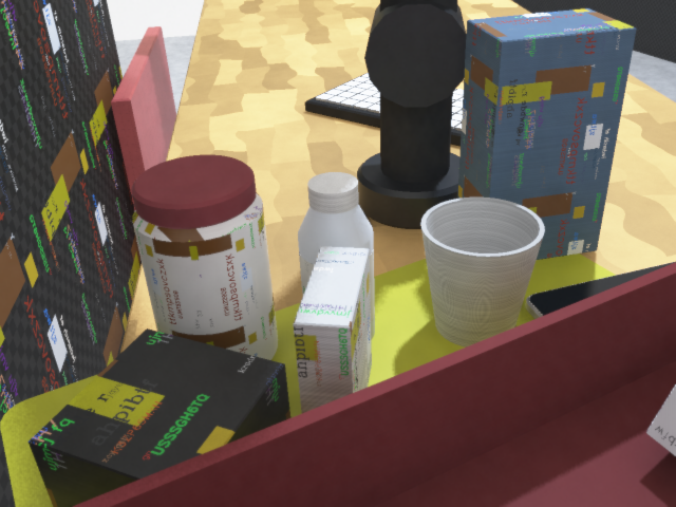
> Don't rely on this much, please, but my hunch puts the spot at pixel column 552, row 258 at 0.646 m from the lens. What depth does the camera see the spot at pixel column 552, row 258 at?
Approx. 0.535 m.
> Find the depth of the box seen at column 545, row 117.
Approx. 0.472 m.
